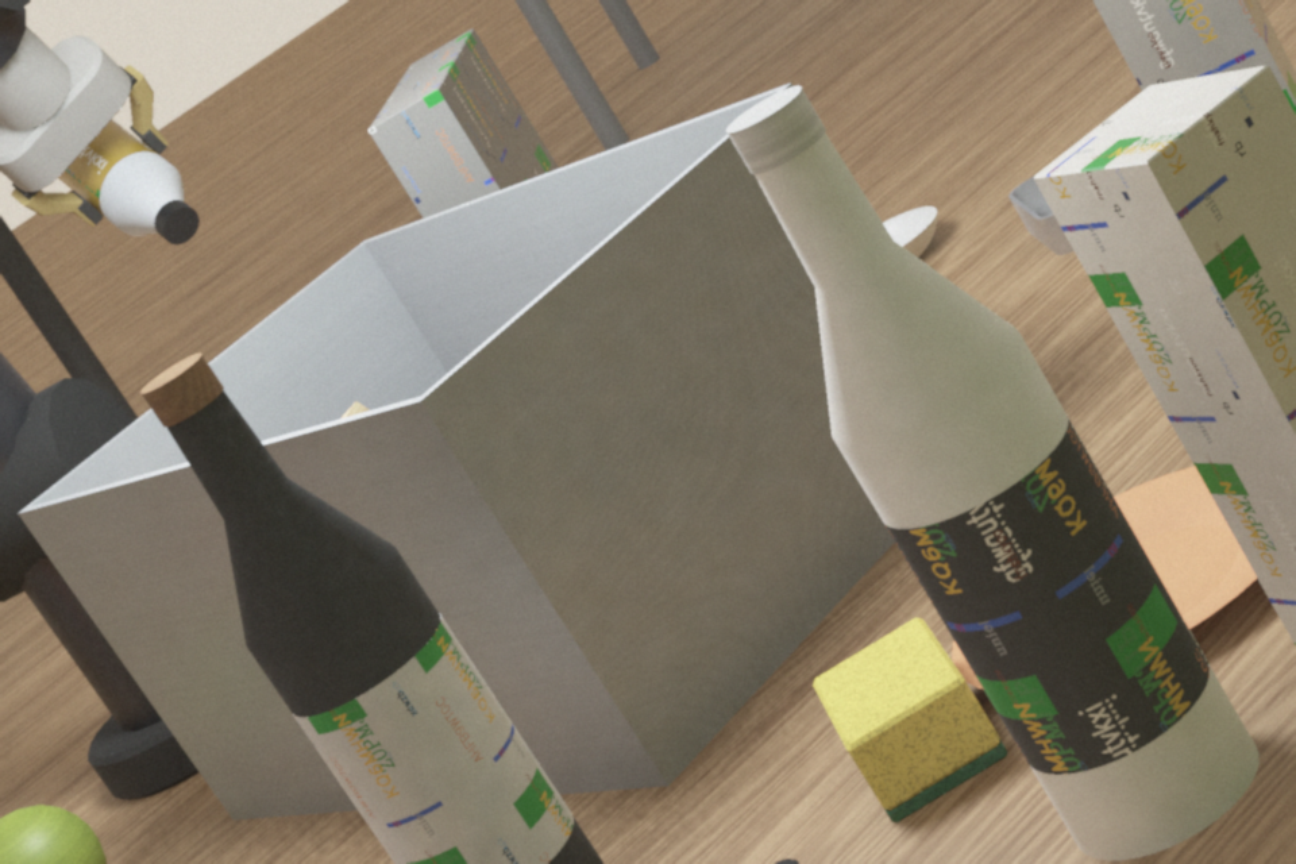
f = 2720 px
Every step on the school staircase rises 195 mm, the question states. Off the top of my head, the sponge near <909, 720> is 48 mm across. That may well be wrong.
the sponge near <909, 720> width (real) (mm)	54
